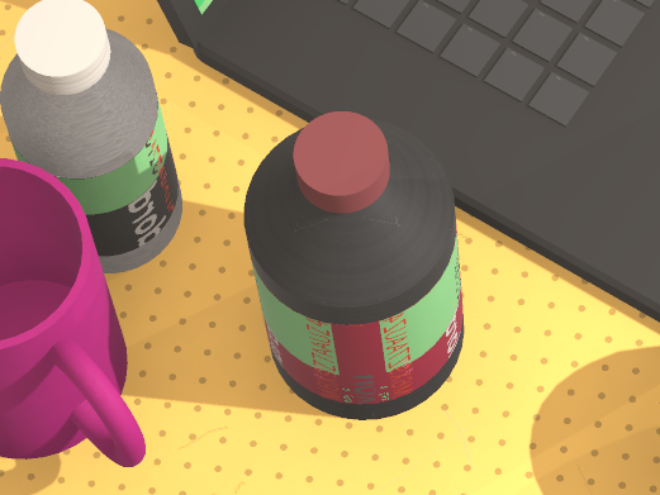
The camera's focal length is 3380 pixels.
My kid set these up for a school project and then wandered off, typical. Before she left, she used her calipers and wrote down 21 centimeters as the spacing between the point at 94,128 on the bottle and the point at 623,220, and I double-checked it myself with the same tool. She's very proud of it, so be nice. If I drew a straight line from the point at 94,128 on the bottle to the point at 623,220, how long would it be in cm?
Based on your figure, 21cm.

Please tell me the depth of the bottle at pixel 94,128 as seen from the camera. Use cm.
The camera is 119.1cm from the bottle at pixel 94,128.

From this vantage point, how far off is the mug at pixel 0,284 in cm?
The camera is 128.2cm from the mug at pixel 0,284.

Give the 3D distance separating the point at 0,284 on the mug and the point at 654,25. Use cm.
27cm

